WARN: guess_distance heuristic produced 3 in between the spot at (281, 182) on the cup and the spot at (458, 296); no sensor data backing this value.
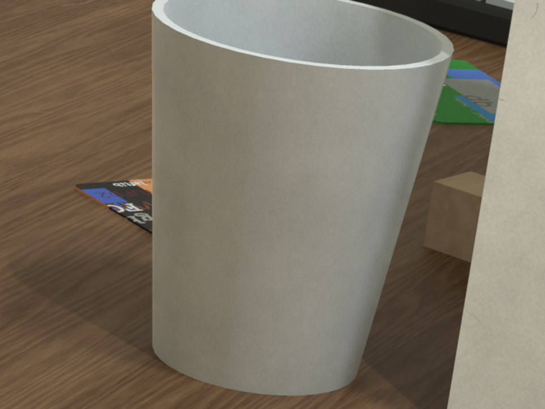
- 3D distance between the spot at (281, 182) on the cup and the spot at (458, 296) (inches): 5.7
